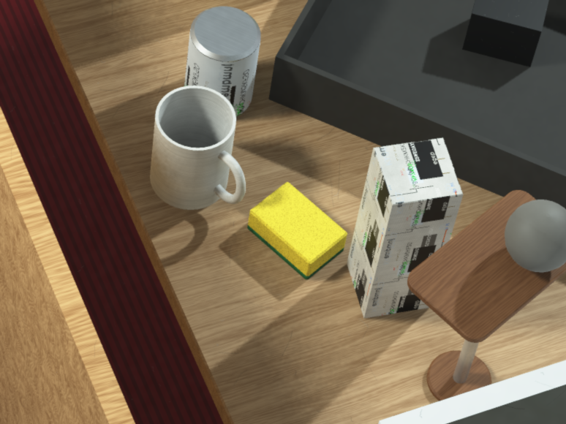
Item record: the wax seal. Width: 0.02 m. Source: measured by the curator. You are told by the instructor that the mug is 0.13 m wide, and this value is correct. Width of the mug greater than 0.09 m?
yes
